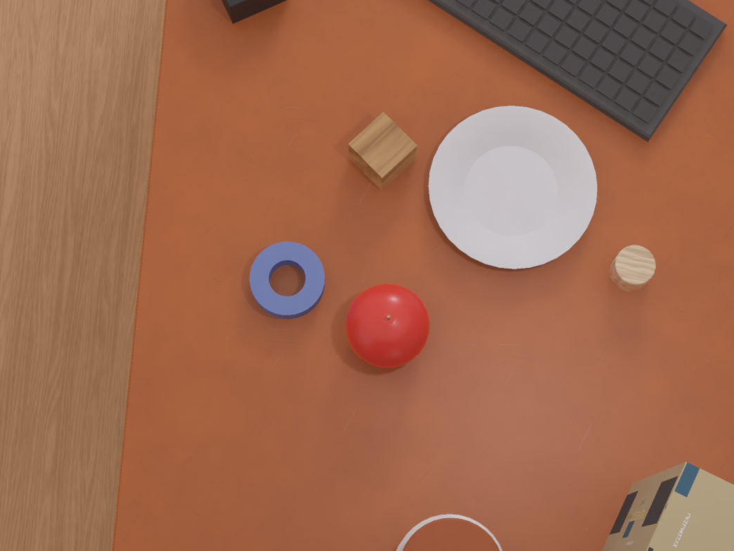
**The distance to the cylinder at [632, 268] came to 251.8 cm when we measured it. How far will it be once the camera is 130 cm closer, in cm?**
121.8 cm.

